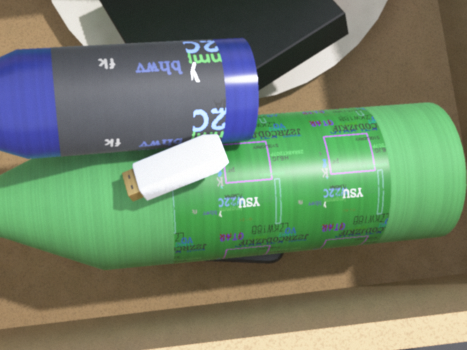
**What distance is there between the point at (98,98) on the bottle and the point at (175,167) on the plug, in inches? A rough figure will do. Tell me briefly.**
I get 2 inches.

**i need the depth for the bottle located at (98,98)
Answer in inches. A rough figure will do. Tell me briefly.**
About 11 inches.

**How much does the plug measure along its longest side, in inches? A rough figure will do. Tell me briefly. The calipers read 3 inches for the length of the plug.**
3 inches end to end.

